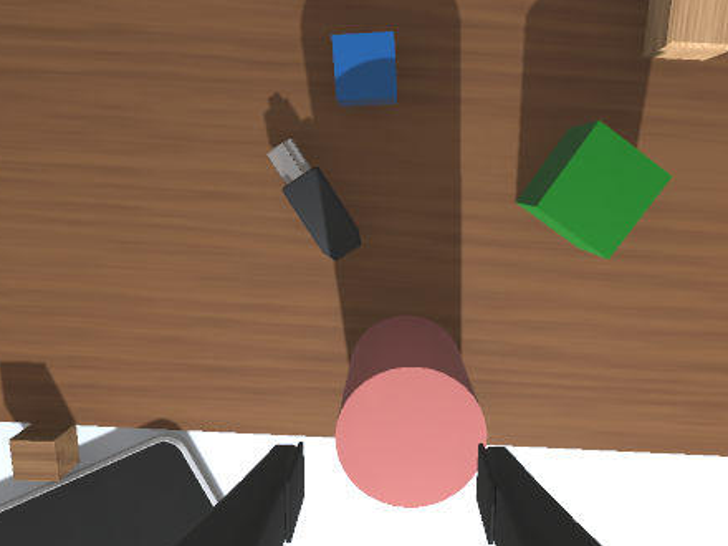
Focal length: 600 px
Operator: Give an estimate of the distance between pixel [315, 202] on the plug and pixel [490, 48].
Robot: 3.8in.
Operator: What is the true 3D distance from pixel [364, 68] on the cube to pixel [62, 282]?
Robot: 6.4in.
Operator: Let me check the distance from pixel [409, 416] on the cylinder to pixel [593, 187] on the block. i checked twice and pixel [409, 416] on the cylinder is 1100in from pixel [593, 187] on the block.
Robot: About 4.3in, going by the photo. Is 1100in a typo?
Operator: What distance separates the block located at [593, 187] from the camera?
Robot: 8.8in.
